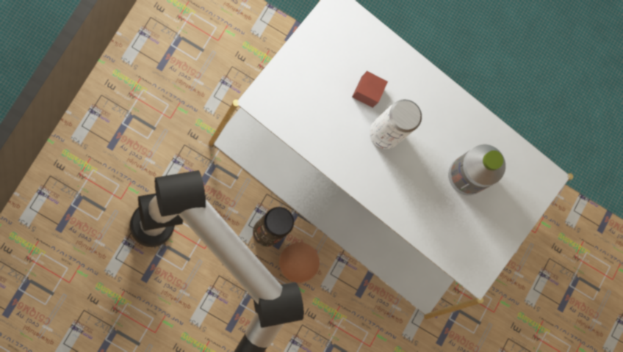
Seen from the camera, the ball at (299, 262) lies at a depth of 2.43 meters.
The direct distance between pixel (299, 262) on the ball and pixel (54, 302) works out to 0.43 meters.
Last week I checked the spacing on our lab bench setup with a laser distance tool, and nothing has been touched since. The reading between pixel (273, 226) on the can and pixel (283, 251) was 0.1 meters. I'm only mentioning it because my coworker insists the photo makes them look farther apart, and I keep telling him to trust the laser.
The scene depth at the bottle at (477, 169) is 2.13 meters.
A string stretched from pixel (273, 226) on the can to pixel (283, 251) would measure 0.1 meters.
